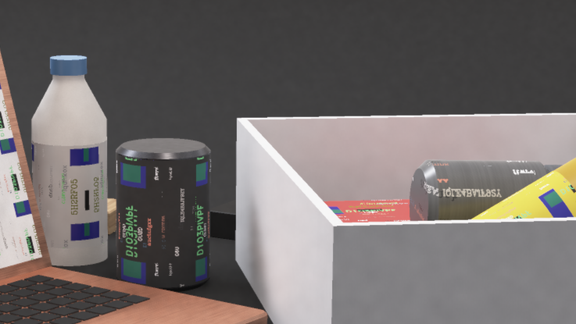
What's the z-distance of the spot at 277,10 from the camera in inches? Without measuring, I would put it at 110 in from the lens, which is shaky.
138.1 in.
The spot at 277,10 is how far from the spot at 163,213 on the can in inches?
88.2 in.
